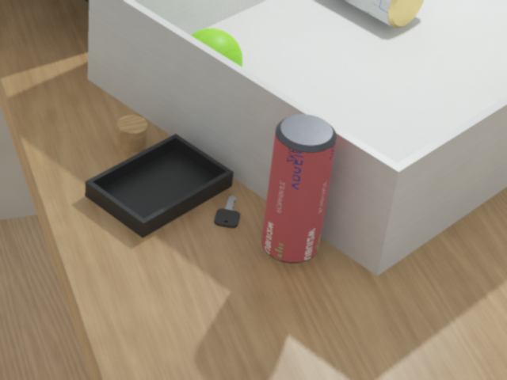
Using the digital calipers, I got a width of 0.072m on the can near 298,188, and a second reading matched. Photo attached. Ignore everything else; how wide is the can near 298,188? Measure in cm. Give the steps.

Physical size = 7.2 cm (given)
Answer: 7.2 cm
